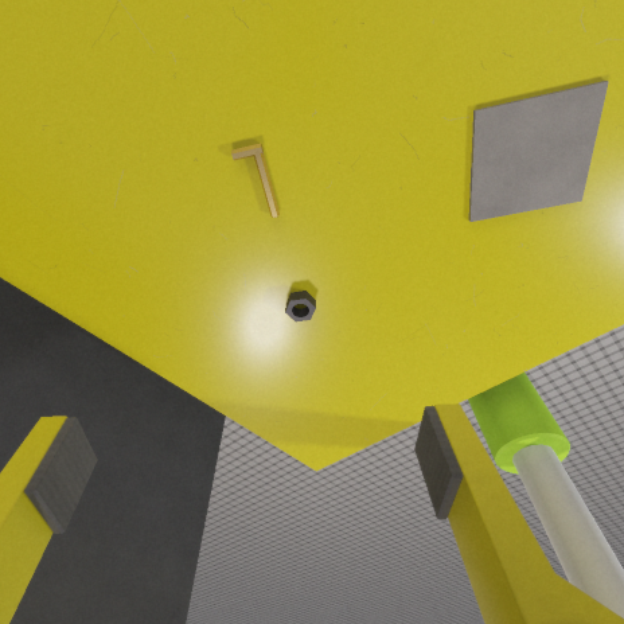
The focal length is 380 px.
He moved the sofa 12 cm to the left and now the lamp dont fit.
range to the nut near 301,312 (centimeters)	36.8
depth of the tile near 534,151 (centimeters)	28.2
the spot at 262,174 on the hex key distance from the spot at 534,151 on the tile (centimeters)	20.2
